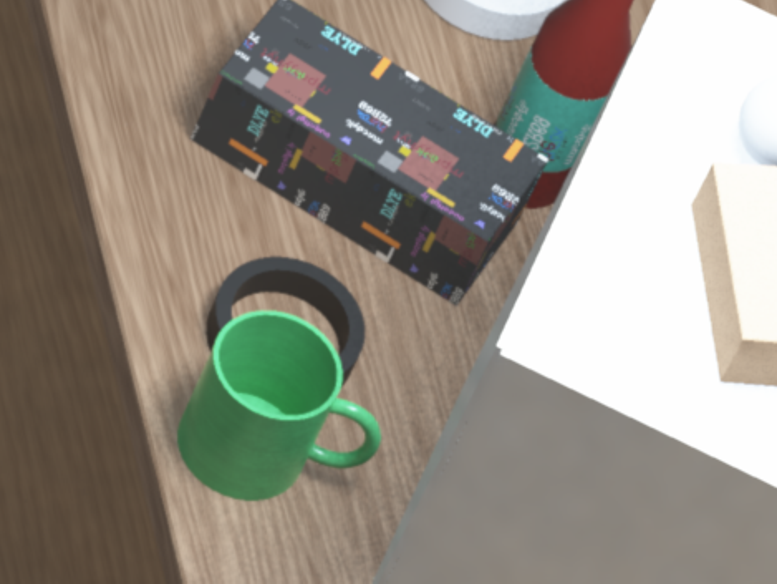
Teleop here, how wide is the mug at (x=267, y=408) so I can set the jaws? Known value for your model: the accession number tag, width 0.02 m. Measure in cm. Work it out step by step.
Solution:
Distance ≈ 414.1 cm
Edge pixels: (182, 459), (340, 367)
Size in the image = √((340 − 182)² + (459 − 367)²) = 183 px
Focal length ≈ 6780 px
Actual size = distance × size in the image ÷ focal length = 414.1 × 183 ÷ 6780 = 11.2 cm
